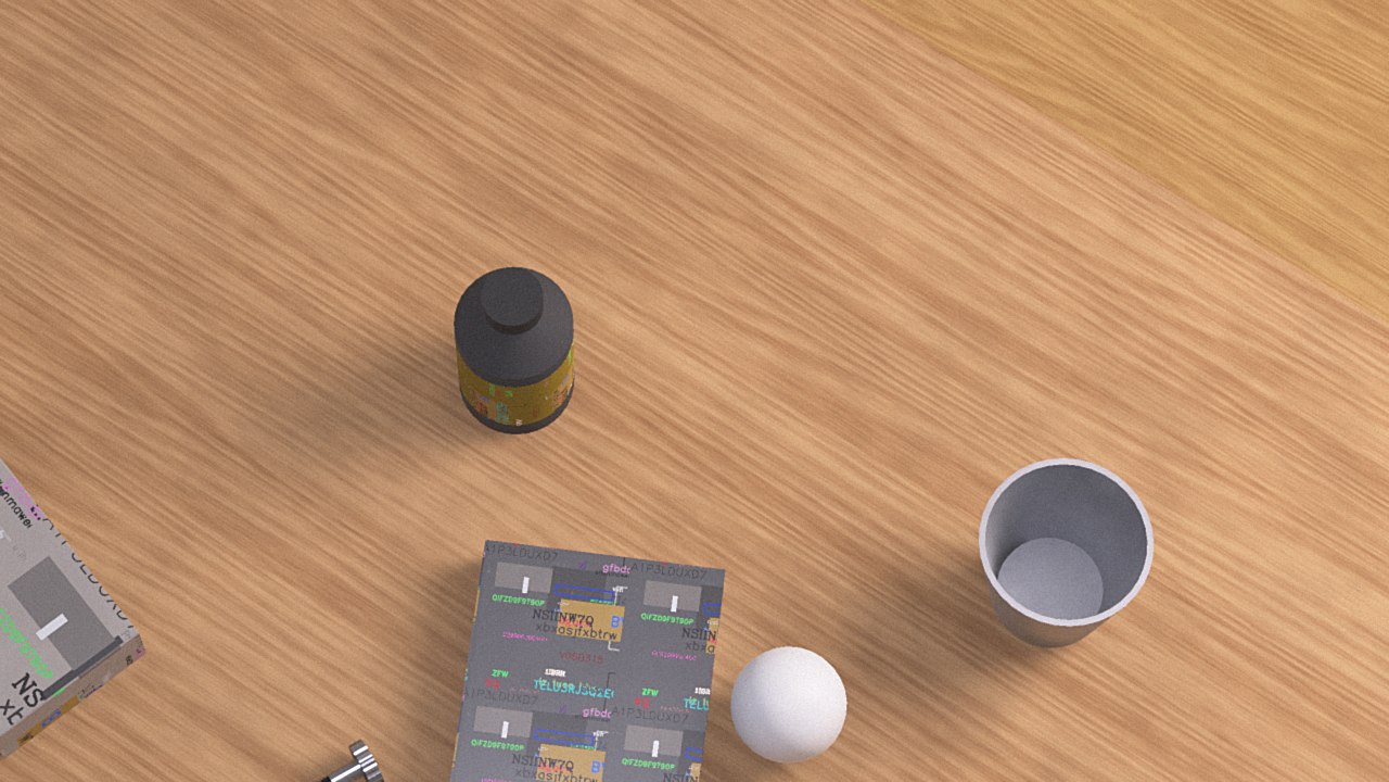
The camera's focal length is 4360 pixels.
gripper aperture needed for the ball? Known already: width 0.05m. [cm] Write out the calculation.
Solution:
True size ≈ 5.0 cm, as given
No estimate is needed, so the answer is 5.0 cm.
